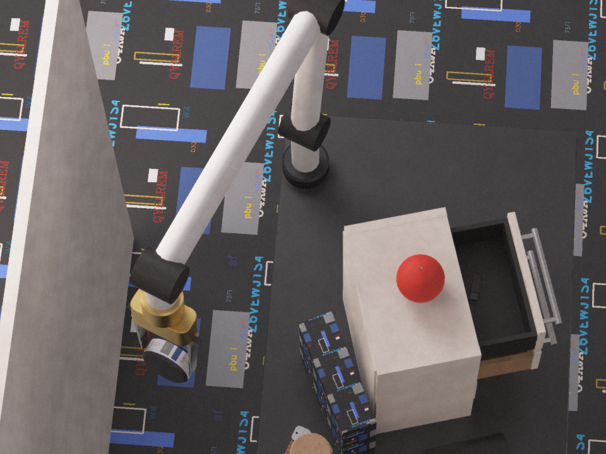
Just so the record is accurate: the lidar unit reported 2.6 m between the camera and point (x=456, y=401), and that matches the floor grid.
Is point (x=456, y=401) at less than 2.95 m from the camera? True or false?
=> True
